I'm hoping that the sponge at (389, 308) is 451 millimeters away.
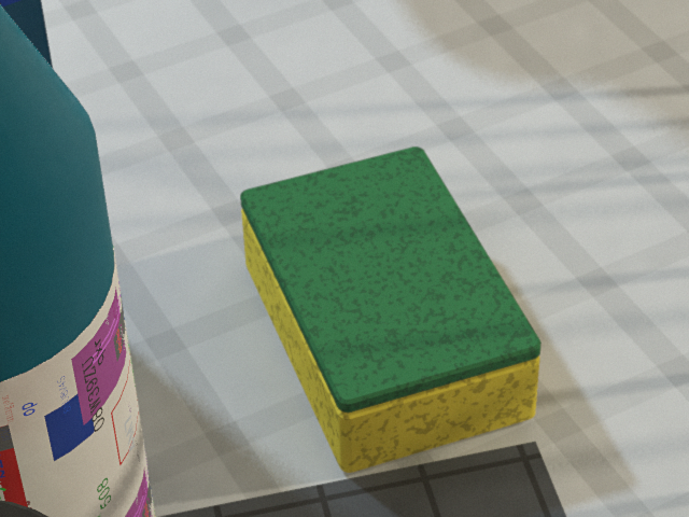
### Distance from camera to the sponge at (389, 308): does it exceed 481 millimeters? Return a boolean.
true

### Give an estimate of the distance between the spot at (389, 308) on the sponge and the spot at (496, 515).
approximately 74 millimeters

